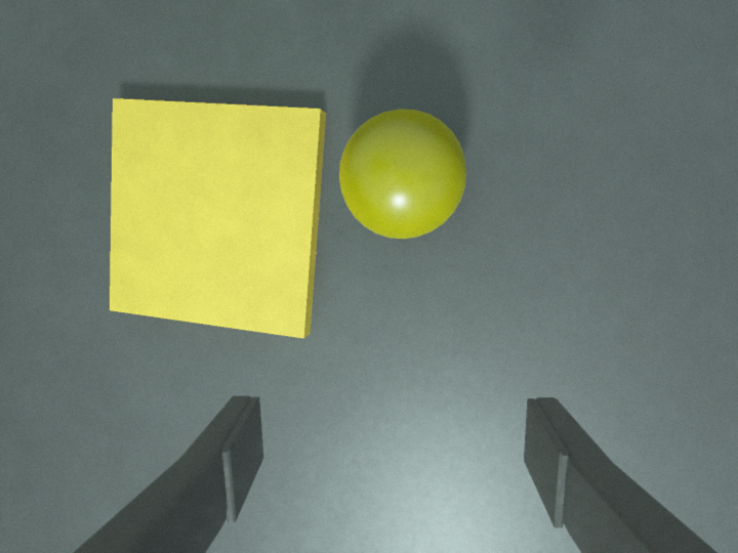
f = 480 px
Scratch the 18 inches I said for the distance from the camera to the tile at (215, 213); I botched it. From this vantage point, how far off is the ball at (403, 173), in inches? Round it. 7 inches.
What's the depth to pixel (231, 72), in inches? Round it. 9 inches.
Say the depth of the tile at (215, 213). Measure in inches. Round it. 9 inches.
